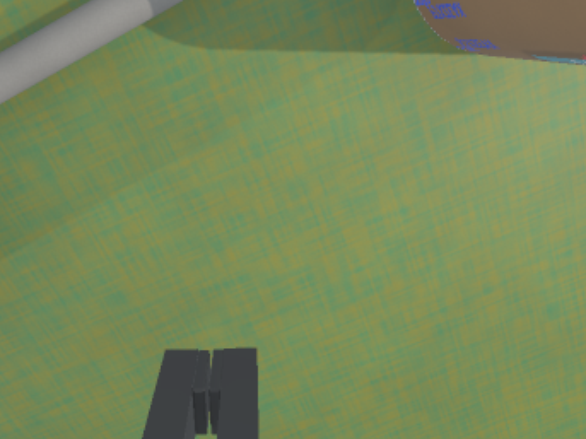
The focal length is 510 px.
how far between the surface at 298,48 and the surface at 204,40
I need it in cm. It's about 3.3 cm.
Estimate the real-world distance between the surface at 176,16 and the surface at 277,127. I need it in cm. Somewhere around 5.1 cm.
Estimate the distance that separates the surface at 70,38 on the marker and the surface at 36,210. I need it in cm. ~6.7 cm
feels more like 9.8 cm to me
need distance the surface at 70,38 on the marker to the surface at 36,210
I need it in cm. ~6.7 cm
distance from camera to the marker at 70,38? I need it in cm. The depth is 15.9 cm.
